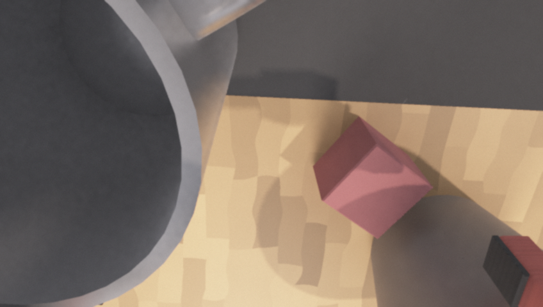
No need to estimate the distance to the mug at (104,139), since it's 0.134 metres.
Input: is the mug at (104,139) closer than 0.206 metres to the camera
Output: Yes.
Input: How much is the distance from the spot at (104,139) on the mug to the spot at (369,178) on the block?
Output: 0.092 metres.
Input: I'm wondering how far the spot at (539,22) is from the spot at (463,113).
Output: 0.042 metres.
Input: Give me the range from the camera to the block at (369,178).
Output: 0.145 metres.
